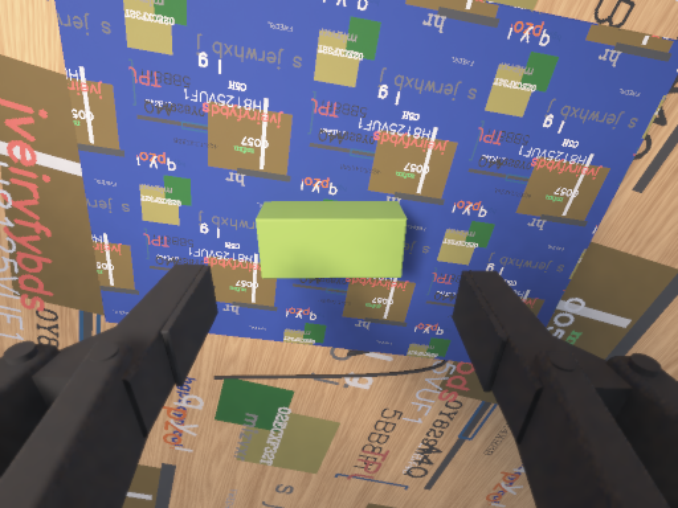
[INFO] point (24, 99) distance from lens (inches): 8.4
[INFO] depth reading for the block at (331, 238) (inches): 6.2
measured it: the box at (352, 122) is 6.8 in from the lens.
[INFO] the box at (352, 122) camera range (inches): 6.8
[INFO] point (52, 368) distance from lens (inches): 2.8
